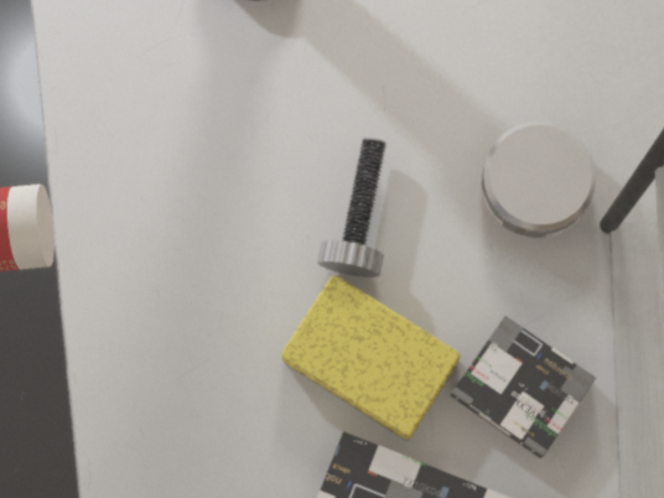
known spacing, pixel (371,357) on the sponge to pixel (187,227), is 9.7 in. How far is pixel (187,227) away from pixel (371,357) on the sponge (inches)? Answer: I get 9.7 in.
